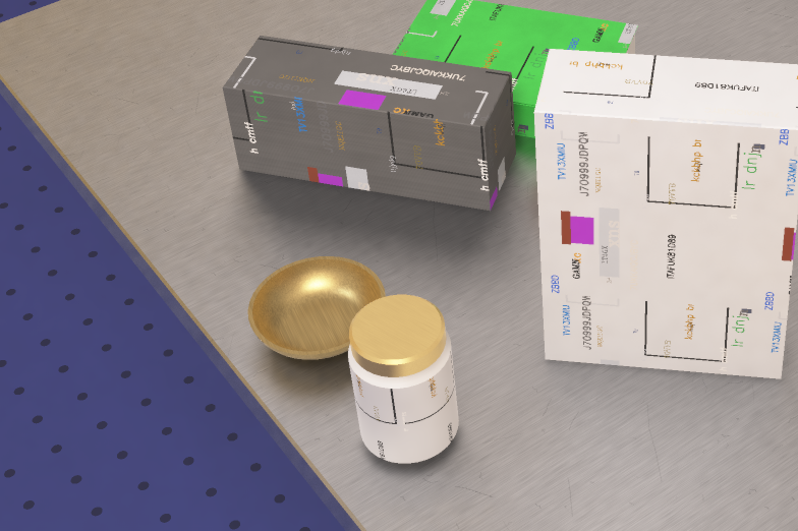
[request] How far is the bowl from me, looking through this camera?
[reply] 1.05 m.
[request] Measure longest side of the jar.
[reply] 0.106 m.
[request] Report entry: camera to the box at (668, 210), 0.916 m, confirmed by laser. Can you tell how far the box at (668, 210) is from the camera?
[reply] 0.916 m.
